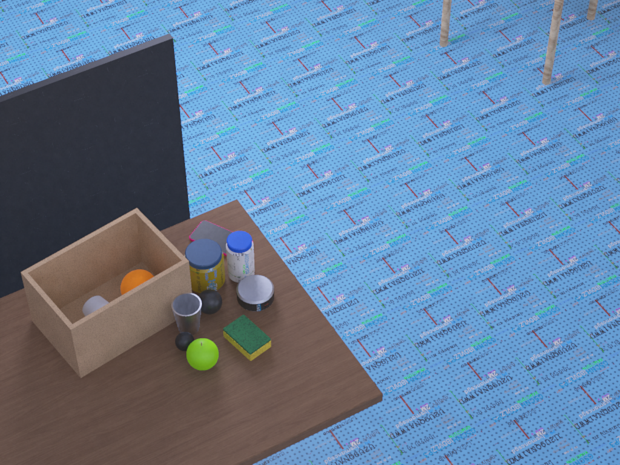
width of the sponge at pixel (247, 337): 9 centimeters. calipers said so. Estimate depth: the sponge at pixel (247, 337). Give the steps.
True size: about 9.0 cm (your figure)
Endpoints: (236, 348), (256, 326)
Size in the image = sqrt((256 - 236)^2 + (348 - 326)^2) = 30 px
Focal length: about 1450 px
Depth = focal length * true size / size in the image = 1450 * 9.0 / 30 = 435.0 cm
